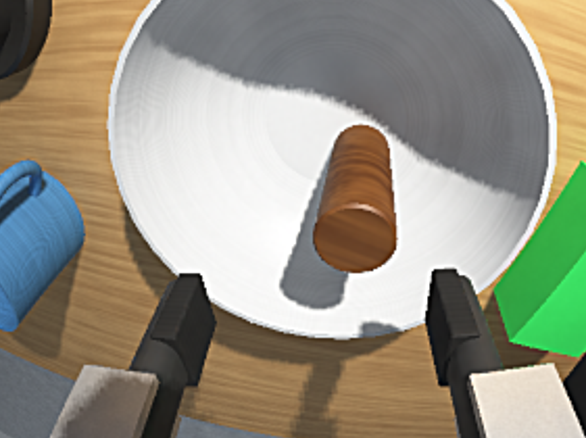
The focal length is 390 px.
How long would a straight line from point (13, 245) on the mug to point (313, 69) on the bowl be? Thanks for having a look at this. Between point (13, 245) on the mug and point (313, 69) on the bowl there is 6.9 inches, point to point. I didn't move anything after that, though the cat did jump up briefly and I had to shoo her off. 6.9 inches
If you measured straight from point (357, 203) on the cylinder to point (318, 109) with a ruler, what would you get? 2.8 inches
